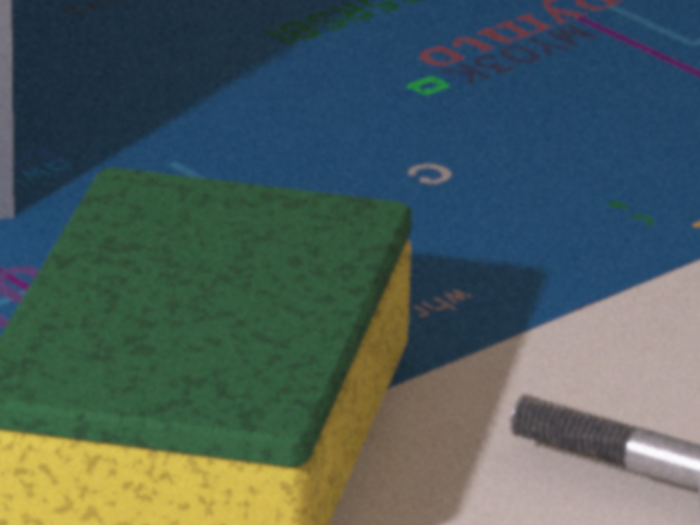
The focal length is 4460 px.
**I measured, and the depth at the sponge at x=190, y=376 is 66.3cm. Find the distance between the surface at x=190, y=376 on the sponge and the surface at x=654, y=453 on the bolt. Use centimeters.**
7.4cm.

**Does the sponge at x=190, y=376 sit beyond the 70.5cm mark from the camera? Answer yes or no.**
No.

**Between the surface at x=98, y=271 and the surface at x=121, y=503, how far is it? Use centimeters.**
4.9cm.

